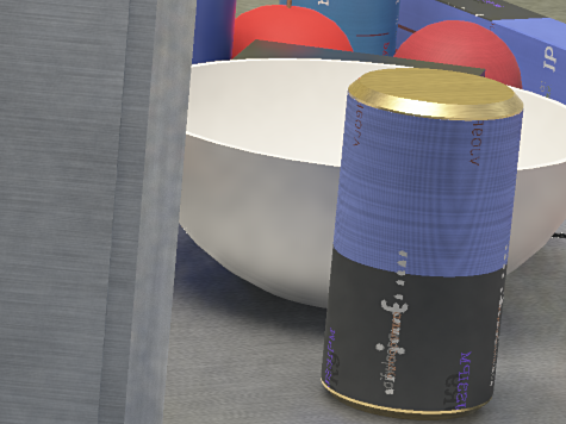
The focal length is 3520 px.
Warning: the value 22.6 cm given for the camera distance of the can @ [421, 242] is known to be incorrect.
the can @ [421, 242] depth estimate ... 129.7 cm.
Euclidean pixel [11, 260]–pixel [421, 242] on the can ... 31.1 cm.
